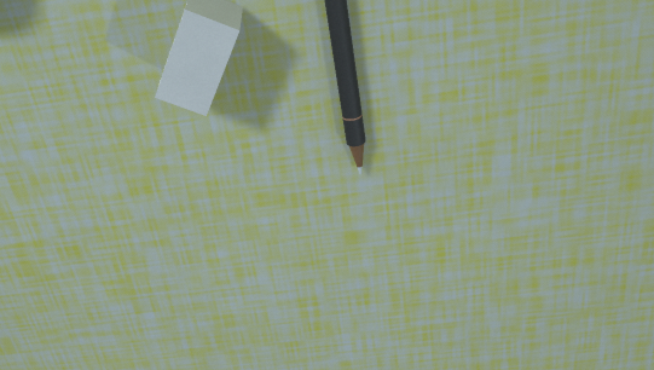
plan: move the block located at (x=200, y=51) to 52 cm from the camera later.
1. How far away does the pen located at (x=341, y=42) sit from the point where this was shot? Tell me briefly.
Relative to the camera, the pen located at (x=341, y=42) sits at a depth of 34.4 cm.
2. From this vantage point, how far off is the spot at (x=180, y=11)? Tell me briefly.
Seen from the camera, the spot at (x=180, y=11) lies at a depth of 34.2 cm.
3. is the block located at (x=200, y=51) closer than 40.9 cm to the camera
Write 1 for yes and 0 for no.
1
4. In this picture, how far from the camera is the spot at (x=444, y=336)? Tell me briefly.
Measured from the camera, the spot at (x=444, y=336) is 45 cm away.
